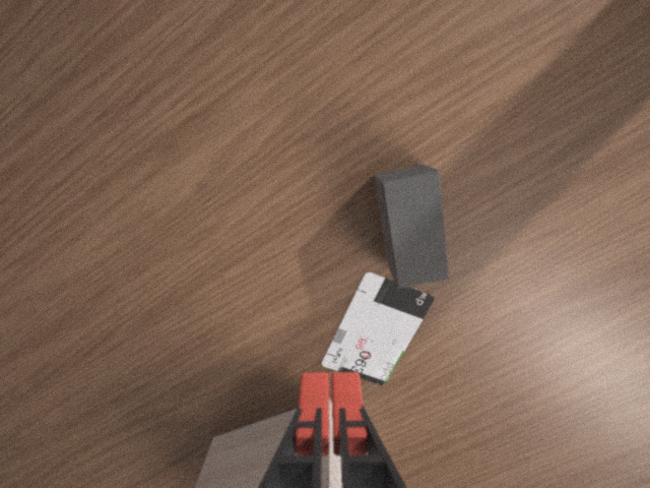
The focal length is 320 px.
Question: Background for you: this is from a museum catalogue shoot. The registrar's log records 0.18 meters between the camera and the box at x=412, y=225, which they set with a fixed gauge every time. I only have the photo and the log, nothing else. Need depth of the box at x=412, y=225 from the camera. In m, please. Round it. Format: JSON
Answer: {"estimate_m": 0.18}

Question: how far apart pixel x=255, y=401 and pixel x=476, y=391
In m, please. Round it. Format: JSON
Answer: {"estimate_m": 0.18}

